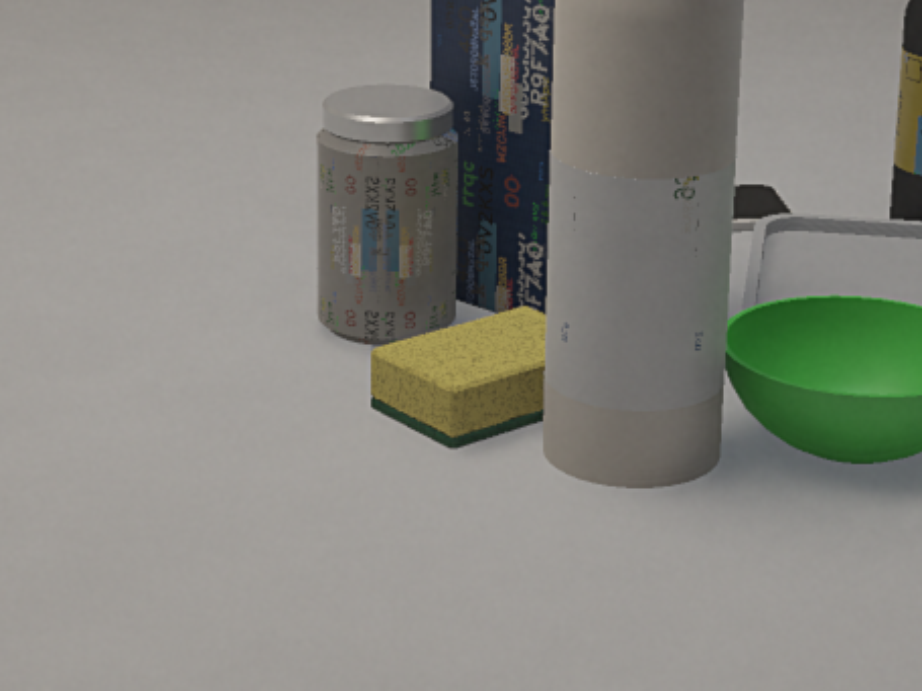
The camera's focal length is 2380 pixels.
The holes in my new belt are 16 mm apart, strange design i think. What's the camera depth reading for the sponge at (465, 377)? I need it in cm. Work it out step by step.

Real size ≈ 9.0 cm
Edges: (376, 409), (544, 362)
Size in the image = √((544 - 376)² + (409 - 362)²) = 174 px
Distance from the camera = focal length · real size / size in the image = 2380 · 9.0 / 174 = 123.1 cm
